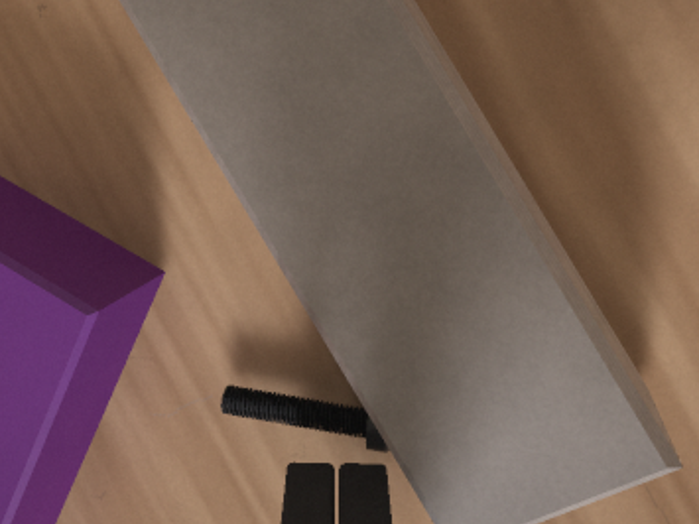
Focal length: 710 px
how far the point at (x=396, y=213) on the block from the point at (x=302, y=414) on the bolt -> 46 millimeters
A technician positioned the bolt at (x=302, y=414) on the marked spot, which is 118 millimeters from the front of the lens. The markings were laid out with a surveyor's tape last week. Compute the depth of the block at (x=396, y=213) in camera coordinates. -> 87 millimeters
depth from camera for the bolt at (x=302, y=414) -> 118 millimeters
